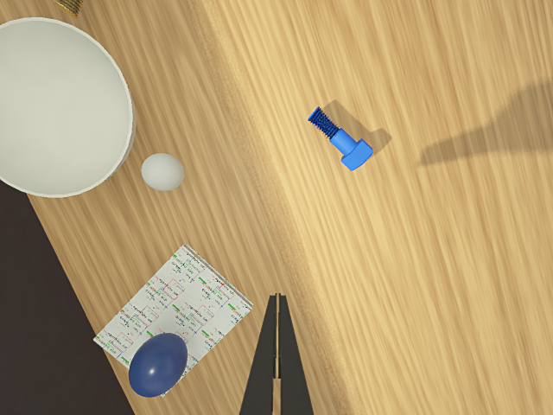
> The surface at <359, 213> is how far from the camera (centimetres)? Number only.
26.3
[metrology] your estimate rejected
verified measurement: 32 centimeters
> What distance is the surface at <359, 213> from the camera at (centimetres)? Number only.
32
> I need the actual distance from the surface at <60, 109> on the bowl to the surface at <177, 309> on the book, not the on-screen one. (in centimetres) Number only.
34.4
